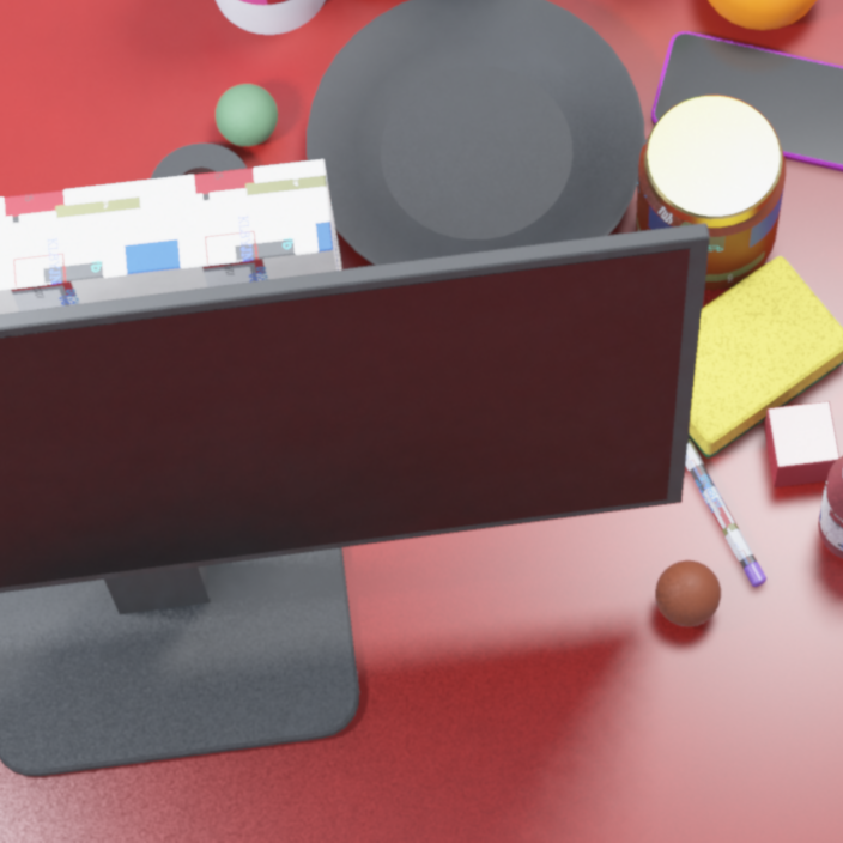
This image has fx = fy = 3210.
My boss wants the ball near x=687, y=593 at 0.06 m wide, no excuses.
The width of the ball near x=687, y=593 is 0.04 m.
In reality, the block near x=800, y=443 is 0.04 m wide.
